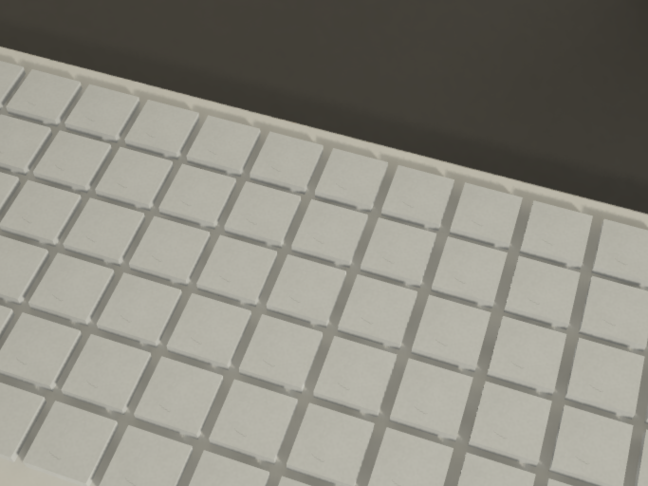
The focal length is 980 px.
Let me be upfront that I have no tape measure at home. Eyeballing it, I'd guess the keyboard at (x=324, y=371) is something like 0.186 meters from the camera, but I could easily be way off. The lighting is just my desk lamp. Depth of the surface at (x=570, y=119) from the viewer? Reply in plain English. Approximately 0.304 meters.
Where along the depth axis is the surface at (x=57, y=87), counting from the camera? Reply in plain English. The camera is 0.287 meters from the surface at (x=57, y=87).
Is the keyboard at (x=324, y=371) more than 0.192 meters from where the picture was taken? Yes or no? Yes
